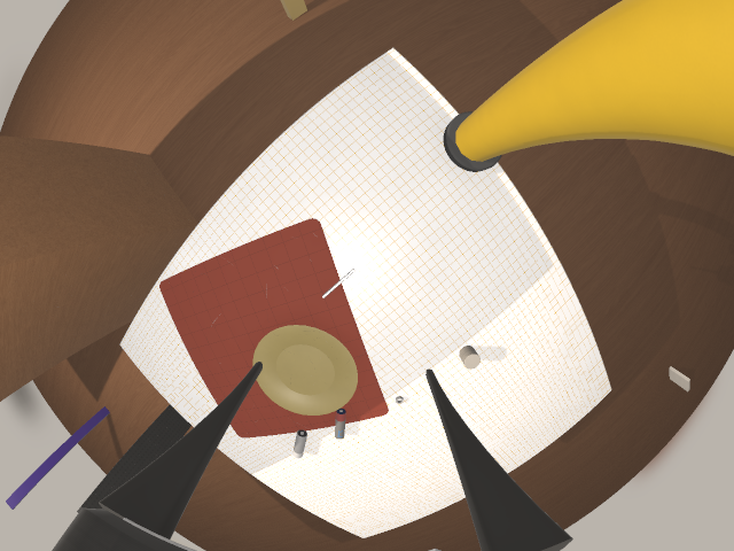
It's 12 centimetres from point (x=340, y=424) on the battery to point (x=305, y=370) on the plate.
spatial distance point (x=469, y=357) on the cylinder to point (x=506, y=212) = 23 centimetres
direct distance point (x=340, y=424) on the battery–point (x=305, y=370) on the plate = 12 centimetres
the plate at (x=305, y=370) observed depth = 45.2 centimetres
